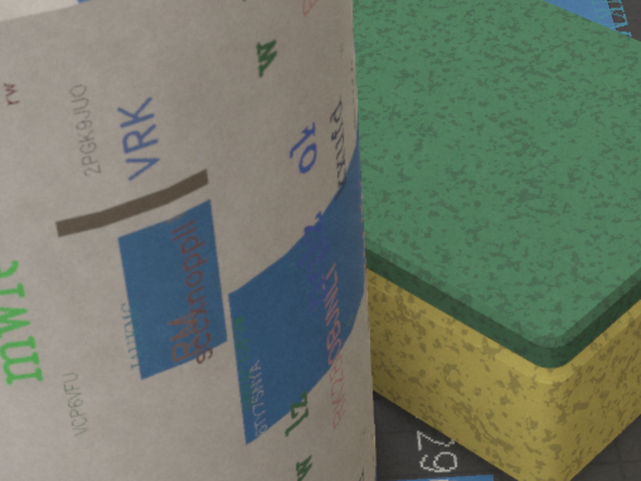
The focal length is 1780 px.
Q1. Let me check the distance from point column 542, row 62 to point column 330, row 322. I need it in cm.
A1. I'd say 9.3 centimeters.

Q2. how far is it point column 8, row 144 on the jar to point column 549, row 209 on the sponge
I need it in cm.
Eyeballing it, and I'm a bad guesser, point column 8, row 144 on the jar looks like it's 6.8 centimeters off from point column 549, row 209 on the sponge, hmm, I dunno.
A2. 11.3 centimeters or so.

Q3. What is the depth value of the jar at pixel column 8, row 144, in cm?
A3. Depth: 17.1 centimeters.

